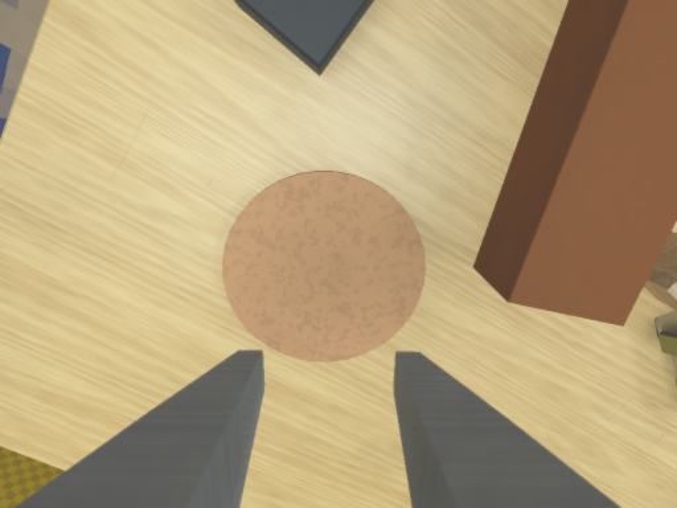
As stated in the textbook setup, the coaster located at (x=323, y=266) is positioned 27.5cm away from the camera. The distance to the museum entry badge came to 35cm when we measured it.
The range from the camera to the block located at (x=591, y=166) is 20.7cm.
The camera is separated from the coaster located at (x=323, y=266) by 27.5cm.
